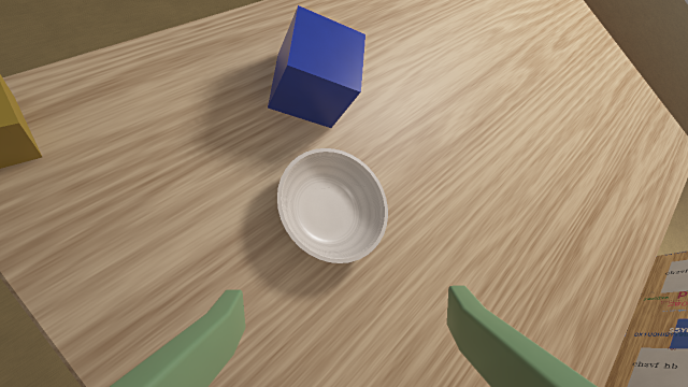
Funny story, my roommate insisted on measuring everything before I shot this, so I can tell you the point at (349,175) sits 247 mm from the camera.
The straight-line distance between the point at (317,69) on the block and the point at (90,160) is 131 mm.
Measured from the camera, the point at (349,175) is 247 mm away.
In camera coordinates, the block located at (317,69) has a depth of 216 mm.
